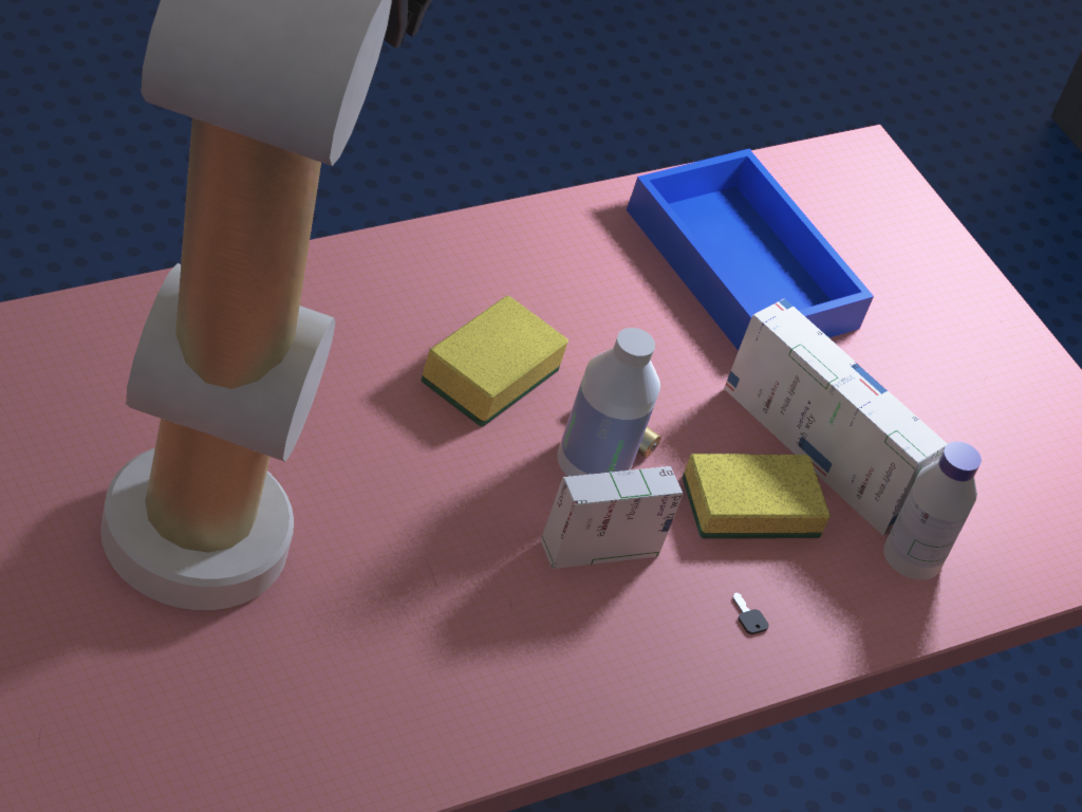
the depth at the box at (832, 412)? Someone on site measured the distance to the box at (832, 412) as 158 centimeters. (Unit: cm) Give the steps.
Distance = 158.0 cm (your figure)
No estimate is needed, so the answer is 158.0 cm.
